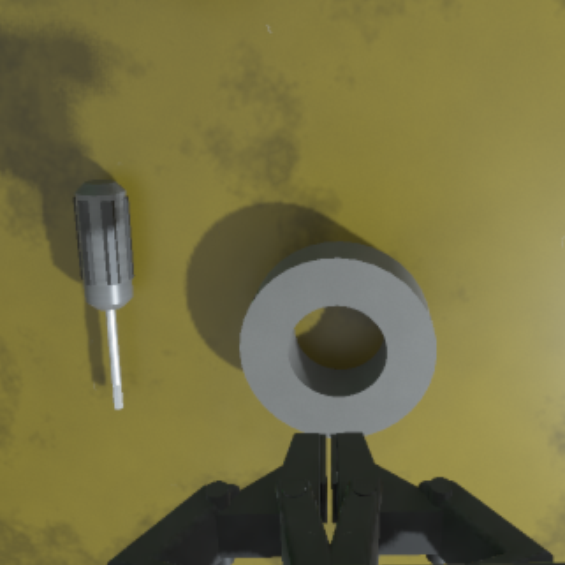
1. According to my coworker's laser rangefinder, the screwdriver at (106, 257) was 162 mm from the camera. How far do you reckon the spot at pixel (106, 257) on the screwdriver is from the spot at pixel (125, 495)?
84 mm
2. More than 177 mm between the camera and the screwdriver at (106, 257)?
No
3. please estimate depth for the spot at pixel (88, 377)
190 mm
